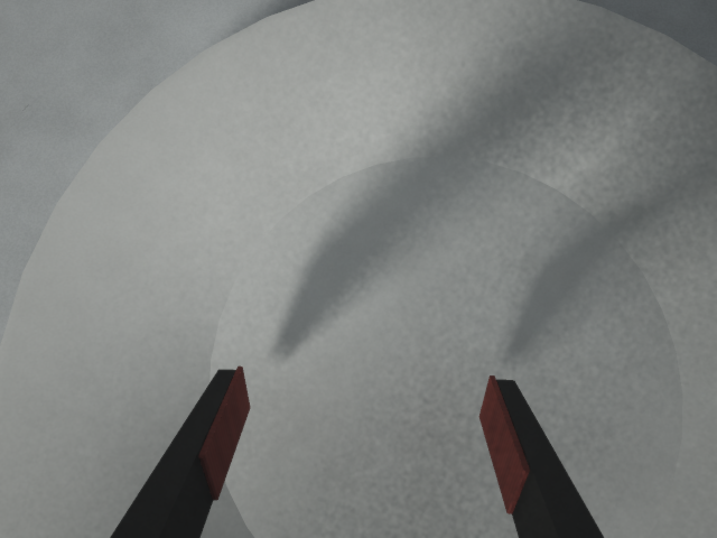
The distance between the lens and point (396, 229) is 12.2 cm.
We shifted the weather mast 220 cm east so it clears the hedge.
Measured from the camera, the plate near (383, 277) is 12 cm away.
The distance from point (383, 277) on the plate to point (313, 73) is 7 cm.
